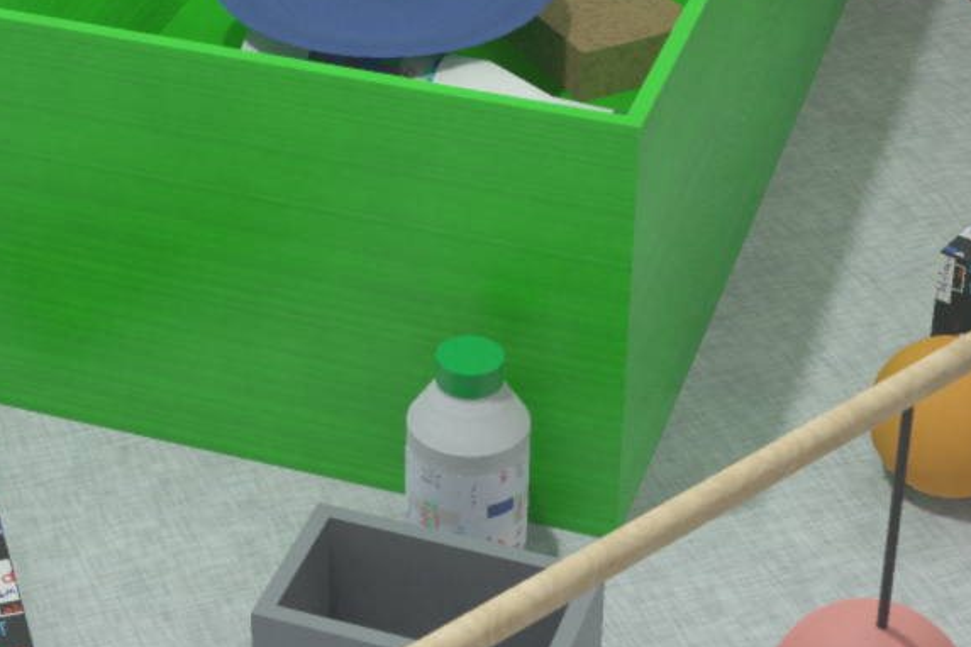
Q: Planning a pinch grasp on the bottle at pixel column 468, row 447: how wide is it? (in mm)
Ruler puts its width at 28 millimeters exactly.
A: 28 millimeters
